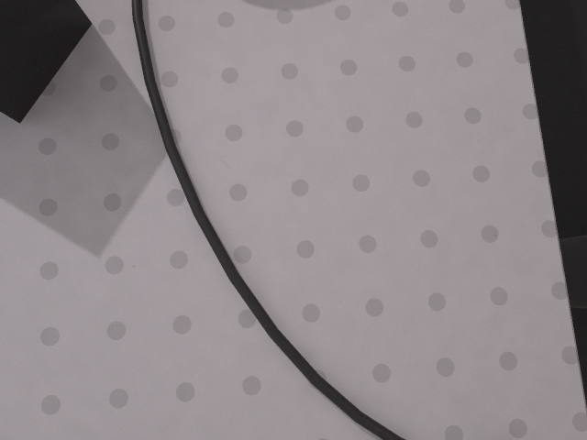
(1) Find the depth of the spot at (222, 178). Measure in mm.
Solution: roughly 217 mm
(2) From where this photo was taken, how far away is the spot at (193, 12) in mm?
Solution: roughly 228 mm
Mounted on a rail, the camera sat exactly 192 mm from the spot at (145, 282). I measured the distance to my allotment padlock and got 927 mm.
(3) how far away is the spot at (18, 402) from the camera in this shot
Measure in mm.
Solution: roughly 184 mm
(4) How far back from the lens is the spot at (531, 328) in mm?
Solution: roughly 194 mm
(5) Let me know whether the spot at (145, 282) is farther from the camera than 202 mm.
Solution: nope
